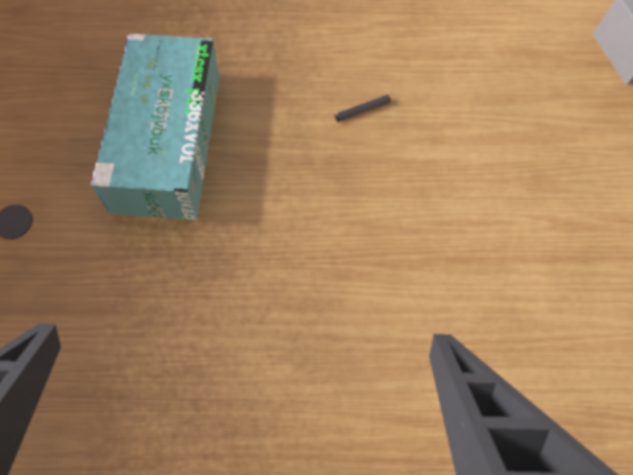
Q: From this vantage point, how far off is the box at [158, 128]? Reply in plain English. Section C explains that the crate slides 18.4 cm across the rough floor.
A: 31.9 cm, roughly.
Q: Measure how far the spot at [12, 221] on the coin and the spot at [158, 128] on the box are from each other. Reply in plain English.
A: Just about 10.7 cm.
